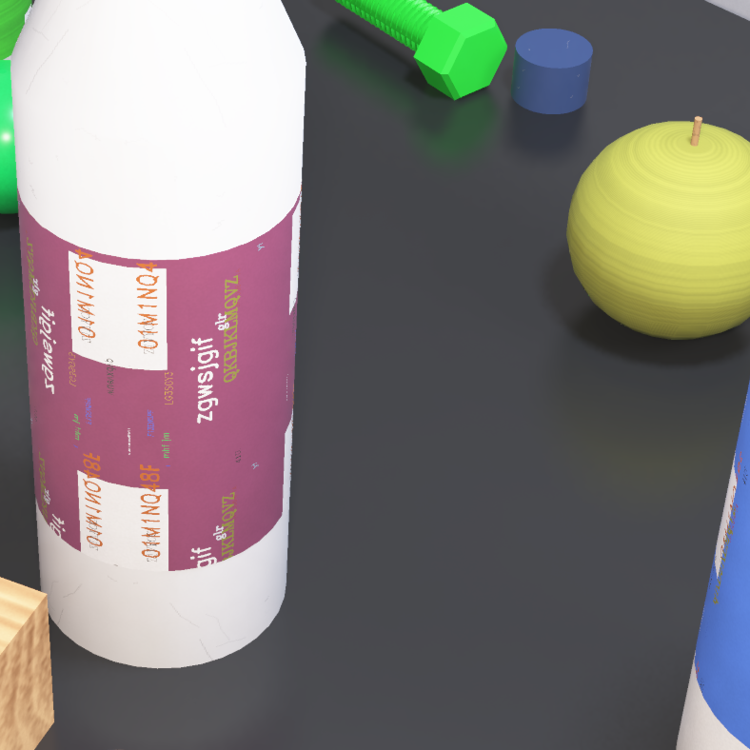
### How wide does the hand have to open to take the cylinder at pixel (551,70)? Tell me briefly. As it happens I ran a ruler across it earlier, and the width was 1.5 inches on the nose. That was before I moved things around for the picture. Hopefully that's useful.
Using the given value, 1.5 inches.

